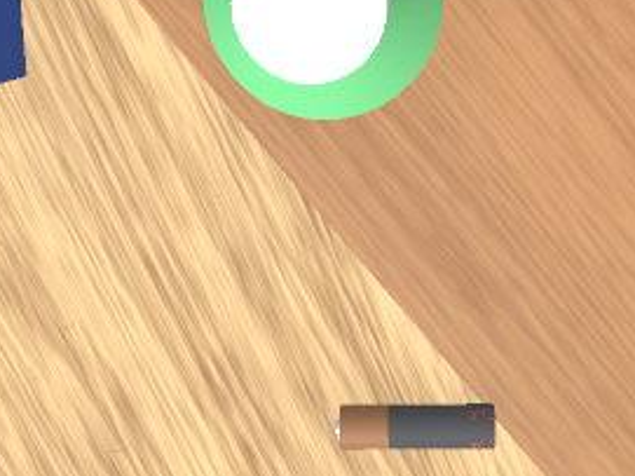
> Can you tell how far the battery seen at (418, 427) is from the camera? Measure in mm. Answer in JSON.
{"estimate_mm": 326}
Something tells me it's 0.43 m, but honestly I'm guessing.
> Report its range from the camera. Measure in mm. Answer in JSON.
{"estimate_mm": 326}
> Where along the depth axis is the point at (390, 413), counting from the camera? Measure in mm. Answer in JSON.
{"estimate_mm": 328}
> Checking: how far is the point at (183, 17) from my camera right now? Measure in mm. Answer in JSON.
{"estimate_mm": 313}
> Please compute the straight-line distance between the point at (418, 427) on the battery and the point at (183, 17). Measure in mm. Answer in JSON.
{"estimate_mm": 146}
